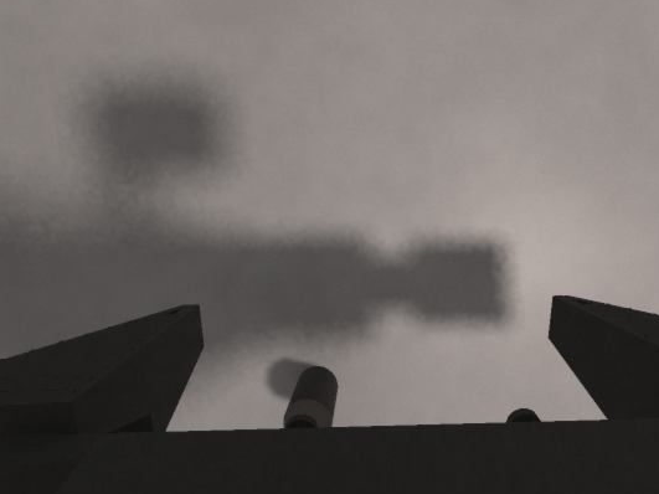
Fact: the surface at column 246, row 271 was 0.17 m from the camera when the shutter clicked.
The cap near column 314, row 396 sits 0.146 m from the camera.
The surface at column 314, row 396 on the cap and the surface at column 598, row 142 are 0.147 m apart.
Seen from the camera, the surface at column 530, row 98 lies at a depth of 0.151 m.
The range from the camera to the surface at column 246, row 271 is 0.17 m.
